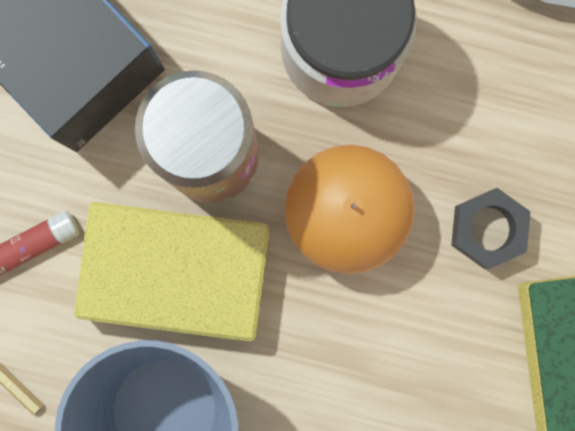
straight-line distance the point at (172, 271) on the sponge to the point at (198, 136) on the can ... 12.2 cm
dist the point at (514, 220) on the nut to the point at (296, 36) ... 16.5 cm
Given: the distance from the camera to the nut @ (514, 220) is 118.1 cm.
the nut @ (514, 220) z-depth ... 118.1 cm
